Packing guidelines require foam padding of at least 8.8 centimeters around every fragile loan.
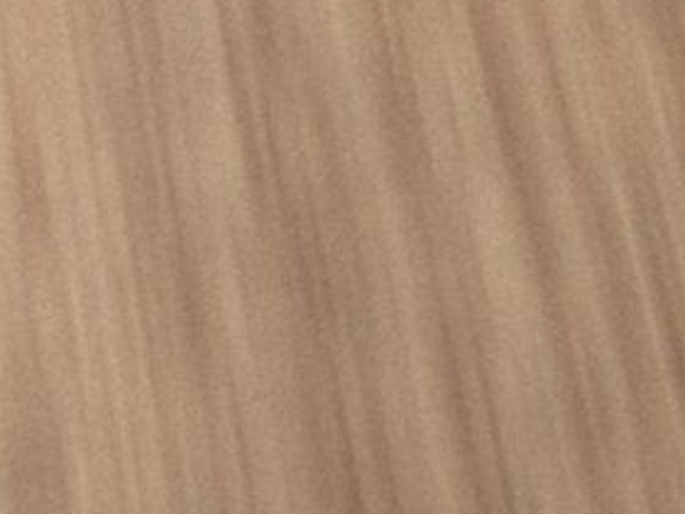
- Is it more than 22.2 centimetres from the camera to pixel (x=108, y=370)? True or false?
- false
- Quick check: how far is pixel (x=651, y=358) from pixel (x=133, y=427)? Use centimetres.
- 6.5 centimetres
